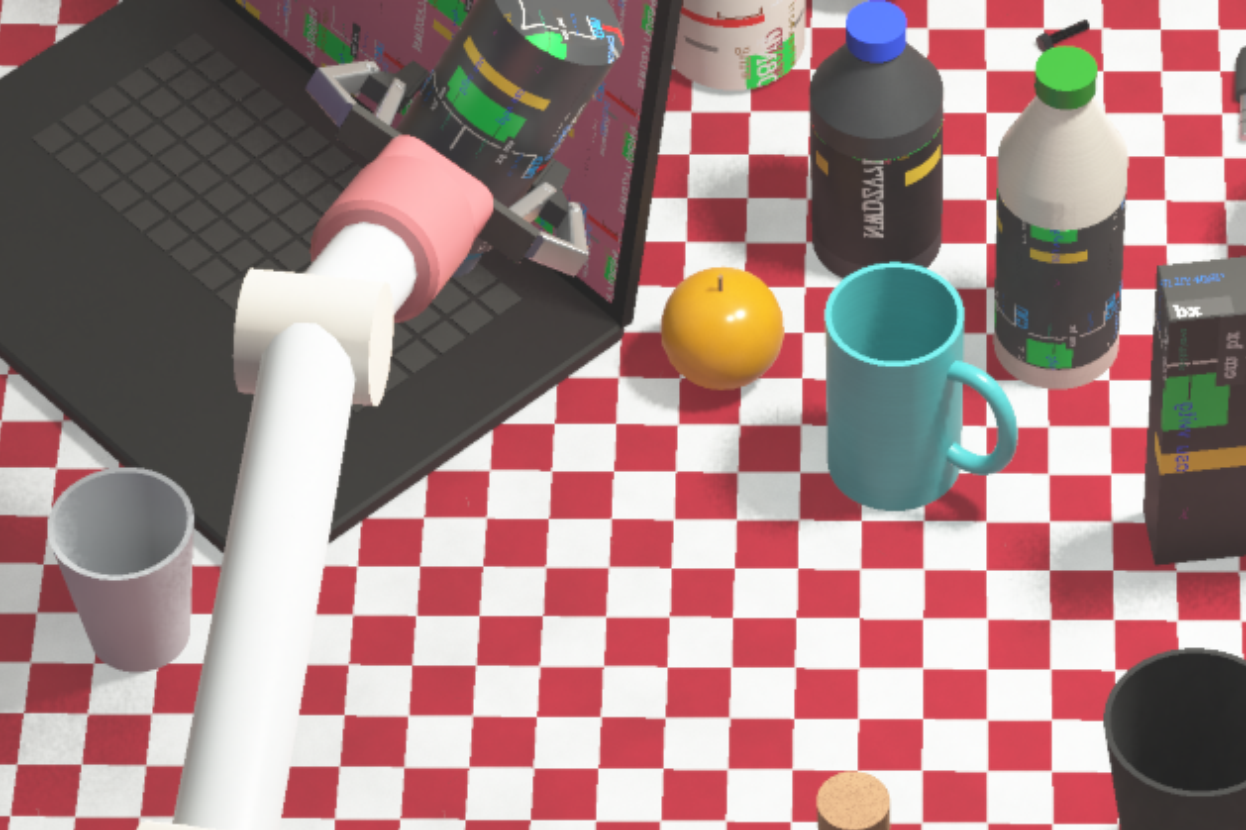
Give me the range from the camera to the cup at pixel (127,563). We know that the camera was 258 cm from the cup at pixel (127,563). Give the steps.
Depth = 258.0 cm (from the question)
So the depth is 258.0 cm.
